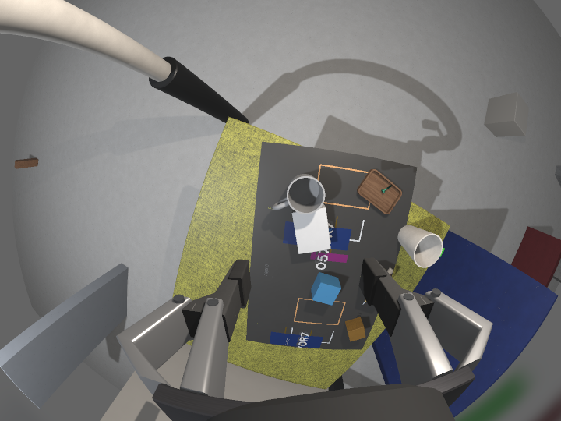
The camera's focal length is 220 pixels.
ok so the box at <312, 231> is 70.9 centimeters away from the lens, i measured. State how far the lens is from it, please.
70.9 centimeters
